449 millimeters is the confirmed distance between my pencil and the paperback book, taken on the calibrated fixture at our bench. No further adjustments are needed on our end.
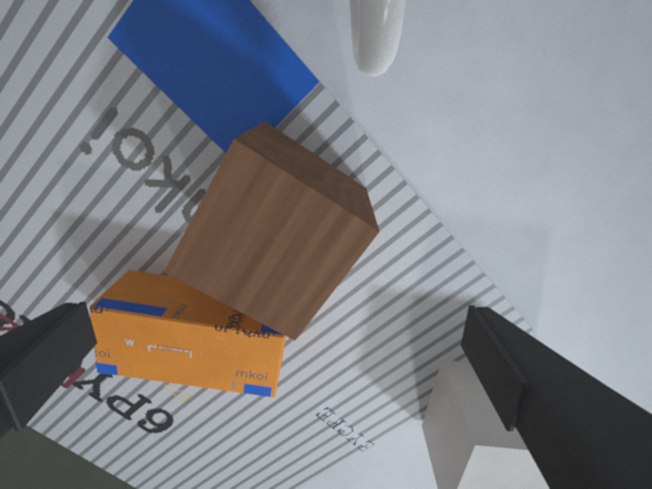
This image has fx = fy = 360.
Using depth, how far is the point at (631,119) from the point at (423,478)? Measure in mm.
238 millimeters.
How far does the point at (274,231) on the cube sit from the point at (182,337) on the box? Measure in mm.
75 millimeters.
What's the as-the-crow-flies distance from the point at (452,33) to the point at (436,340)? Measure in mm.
145 millimeters.
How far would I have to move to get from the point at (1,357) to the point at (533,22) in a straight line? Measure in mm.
190 millimeters.
